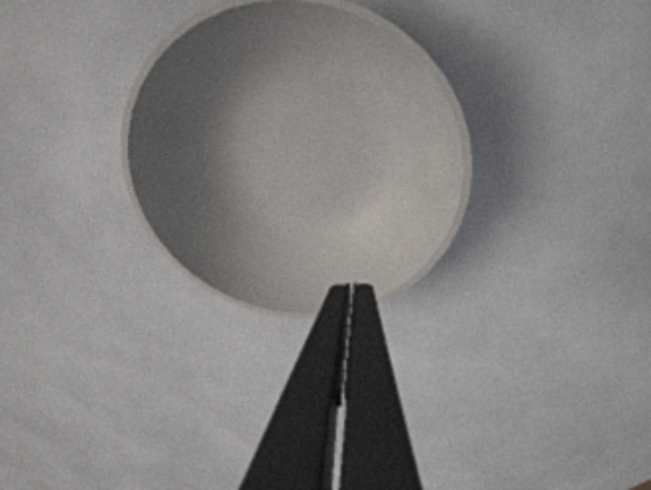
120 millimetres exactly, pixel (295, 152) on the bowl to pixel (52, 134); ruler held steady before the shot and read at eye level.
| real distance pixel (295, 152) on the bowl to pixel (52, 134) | 120 millimetres |
